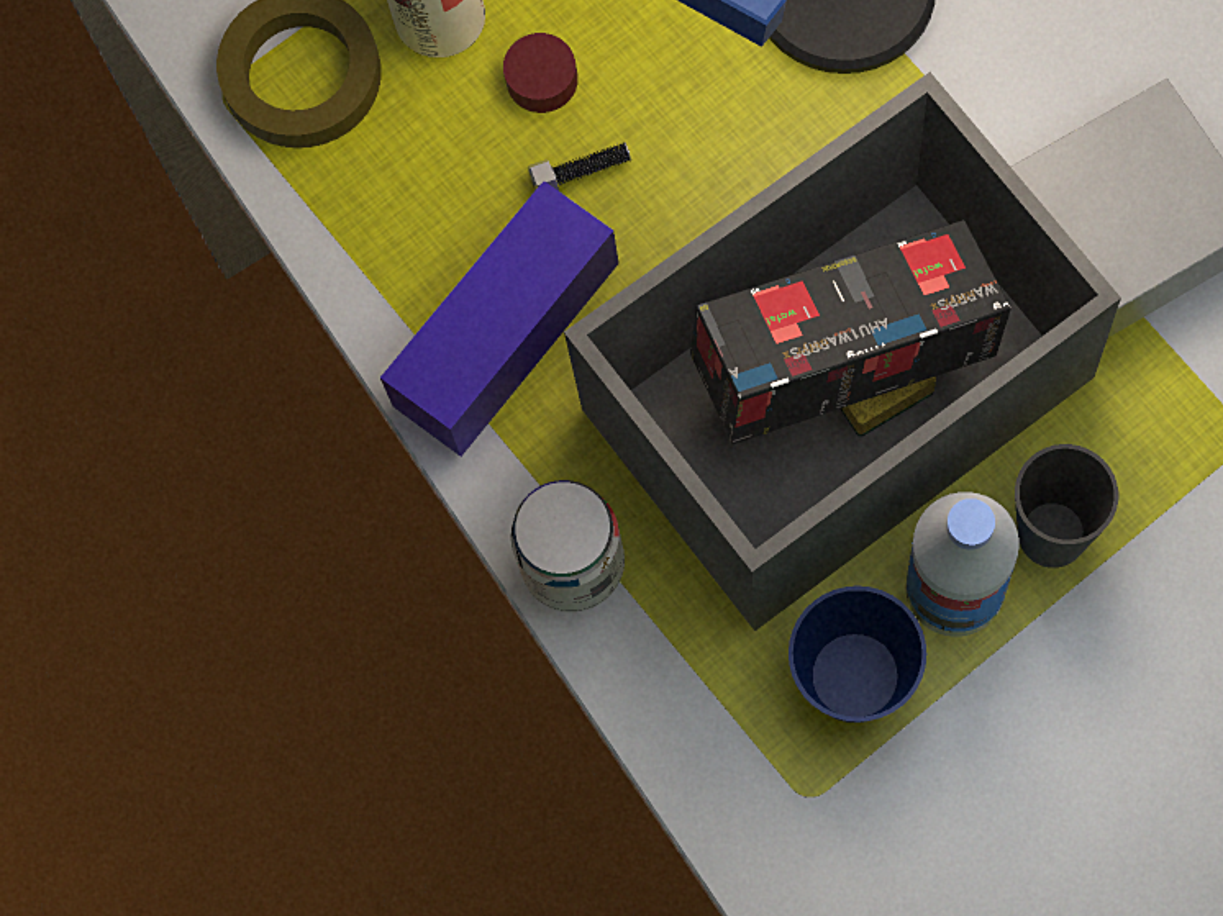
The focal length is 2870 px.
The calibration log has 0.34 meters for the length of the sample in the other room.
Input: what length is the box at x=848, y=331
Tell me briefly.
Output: 0.2 meters.
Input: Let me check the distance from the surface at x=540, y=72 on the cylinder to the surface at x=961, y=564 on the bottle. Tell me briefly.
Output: 0.5 meters
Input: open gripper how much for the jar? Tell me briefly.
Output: Just about 0.07 meters.
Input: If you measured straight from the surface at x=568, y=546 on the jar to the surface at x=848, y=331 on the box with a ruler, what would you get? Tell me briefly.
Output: Just about 0.23 meters.
